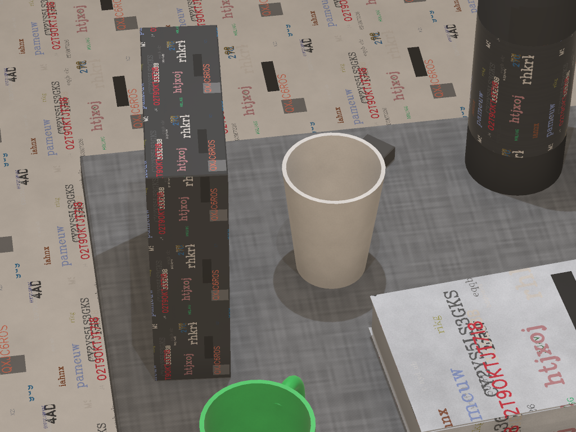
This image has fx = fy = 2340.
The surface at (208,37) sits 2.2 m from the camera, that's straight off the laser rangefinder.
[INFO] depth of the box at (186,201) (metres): 2.1
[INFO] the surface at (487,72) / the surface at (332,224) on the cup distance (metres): 0.2
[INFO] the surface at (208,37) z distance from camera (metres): 2.2
